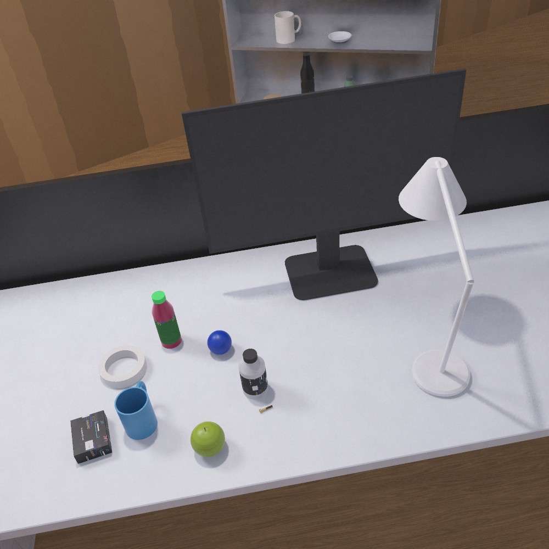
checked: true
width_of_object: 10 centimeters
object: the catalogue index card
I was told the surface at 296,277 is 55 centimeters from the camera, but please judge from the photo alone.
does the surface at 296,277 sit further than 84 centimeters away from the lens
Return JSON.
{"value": true}
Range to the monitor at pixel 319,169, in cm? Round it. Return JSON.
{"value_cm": 134}
